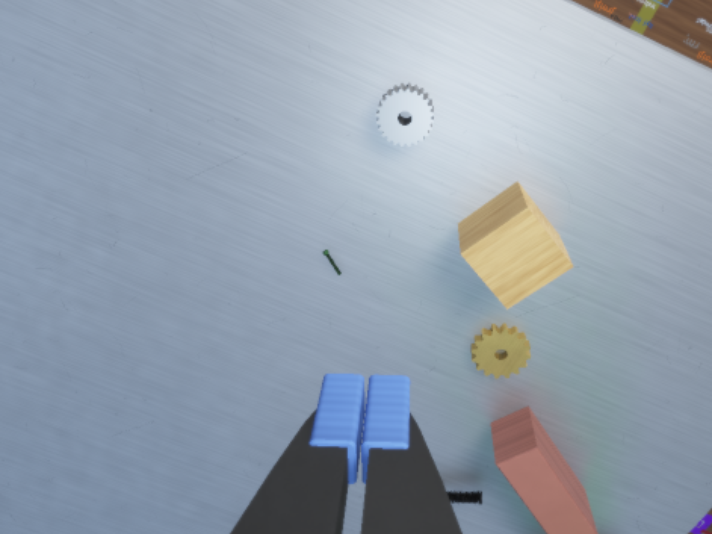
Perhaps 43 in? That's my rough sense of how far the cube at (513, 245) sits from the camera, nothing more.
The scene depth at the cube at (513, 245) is 16 in.
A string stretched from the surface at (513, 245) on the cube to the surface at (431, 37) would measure 6 in.
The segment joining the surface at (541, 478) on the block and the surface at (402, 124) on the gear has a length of 11 in.
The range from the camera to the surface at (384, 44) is 16 in.
